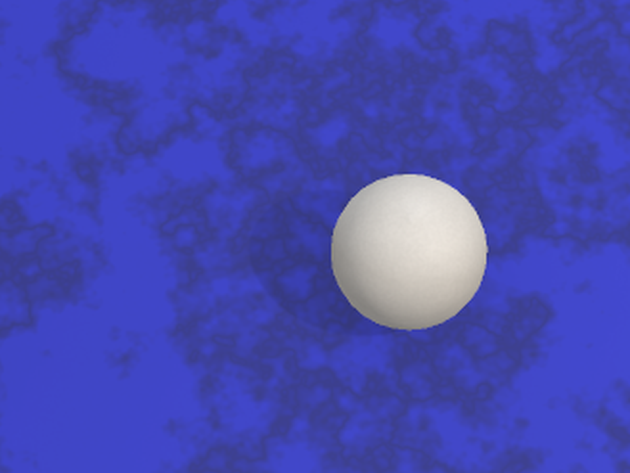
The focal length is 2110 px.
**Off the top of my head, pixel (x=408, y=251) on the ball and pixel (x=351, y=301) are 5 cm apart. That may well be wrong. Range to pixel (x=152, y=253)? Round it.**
Approximately 45 cm.

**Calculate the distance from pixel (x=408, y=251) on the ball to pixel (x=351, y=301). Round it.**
Approximately 2 cm.

